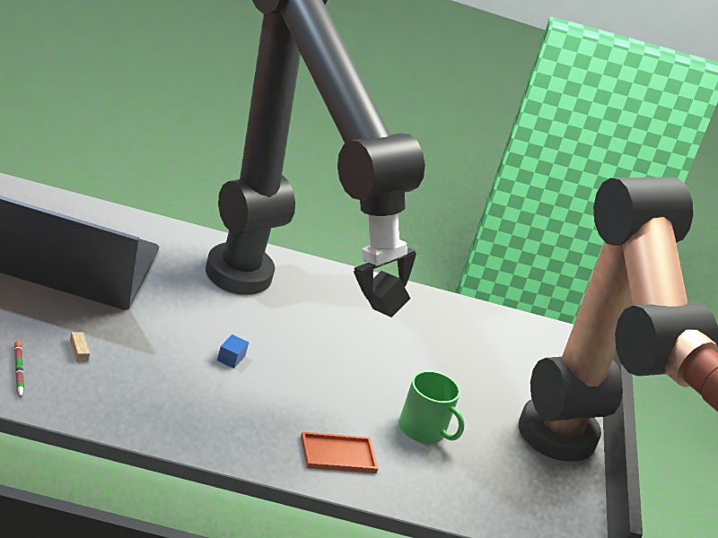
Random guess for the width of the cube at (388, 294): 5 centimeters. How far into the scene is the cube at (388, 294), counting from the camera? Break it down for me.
True size: about 6.2 cm
Edges: (373, 281), (401, 308)
Size in the image = sqrt((401 - 373)^2 + (308 - 281)^2) = 39 px
Focal length: about 1740 px
Depth = focal length * true size / size in the image = 1740 * 6.2 / 39 = 276.6 cm
